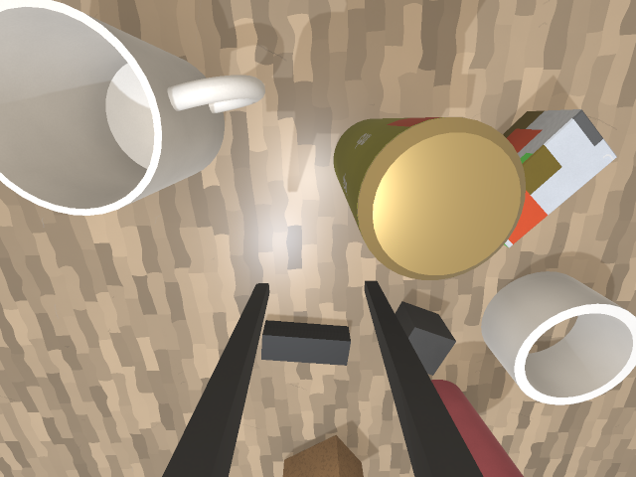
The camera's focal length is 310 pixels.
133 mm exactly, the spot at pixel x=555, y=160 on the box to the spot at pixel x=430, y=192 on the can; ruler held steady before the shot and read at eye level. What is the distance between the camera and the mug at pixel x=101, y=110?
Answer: 200 mm
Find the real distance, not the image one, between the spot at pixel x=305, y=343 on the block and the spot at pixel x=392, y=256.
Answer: 174 mm
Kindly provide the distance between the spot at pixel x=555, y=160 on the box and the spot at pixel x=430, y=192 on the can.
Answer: 133 mm
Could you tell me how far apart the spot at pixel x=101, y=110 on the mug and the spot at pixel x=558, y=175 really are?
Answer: 281 mm
